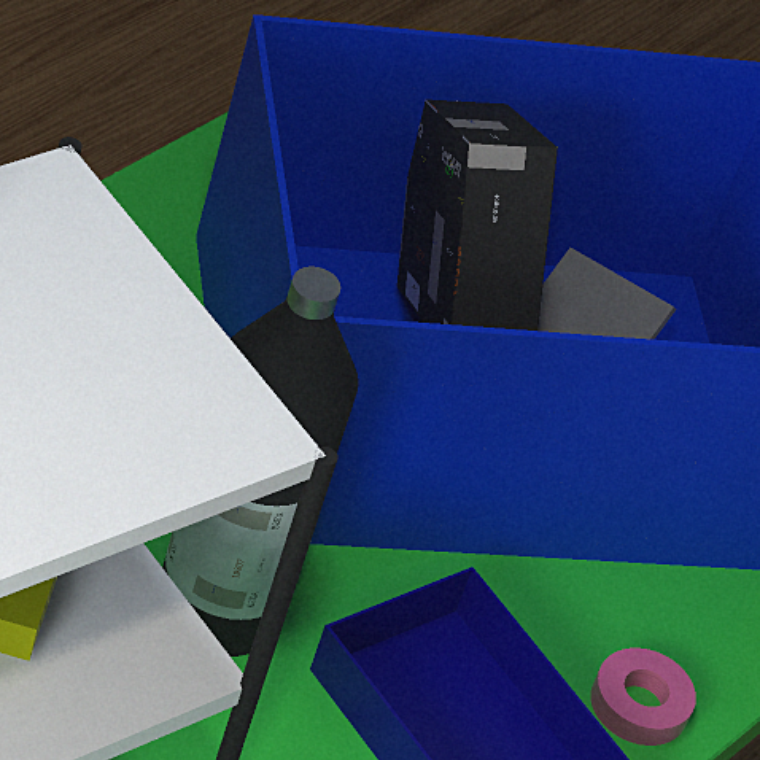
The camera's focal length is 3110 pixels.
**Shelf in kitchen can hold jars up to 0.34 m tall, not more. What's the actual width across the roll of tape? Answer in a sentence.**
I'd put it at 0.07 m.

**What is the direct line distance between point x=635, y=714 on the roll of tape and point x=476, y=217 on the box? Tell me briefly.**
0.35 m or so.

